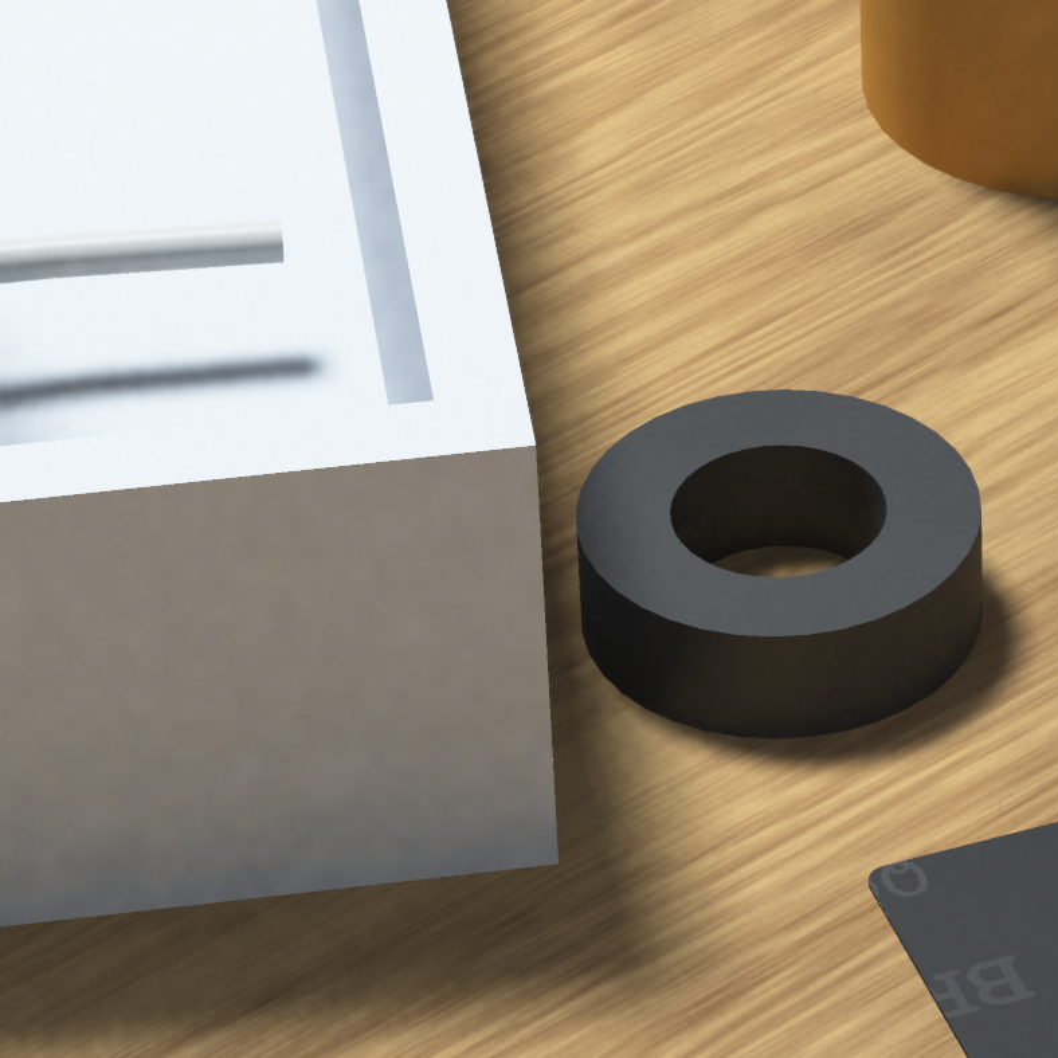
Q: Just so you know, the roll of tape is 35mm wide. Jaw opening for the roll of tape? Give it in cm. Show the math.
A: Physical size = 3.5 cm (as stated)
Answer: 3.5 cm
